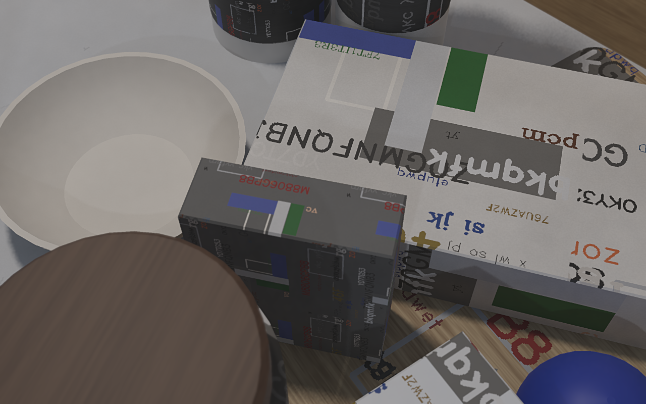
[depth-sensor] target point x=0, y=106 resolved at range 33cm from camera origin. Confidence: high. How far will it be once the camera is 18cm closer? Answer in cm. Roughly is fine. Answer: 15
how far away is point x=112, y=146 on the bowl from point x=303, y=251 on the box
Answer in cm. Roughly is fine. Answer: 13
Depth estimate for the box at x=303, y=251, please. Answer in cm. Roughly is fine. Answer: 22
